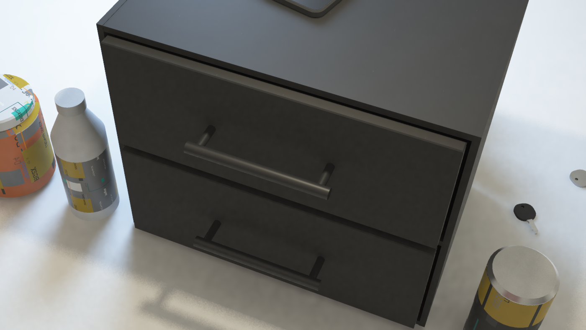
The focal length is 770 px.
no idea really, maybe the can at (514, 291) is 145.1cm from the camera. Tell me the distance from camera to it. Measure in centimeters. 69.1
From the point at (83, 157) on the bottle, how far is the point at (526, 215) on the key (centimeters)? 50.5
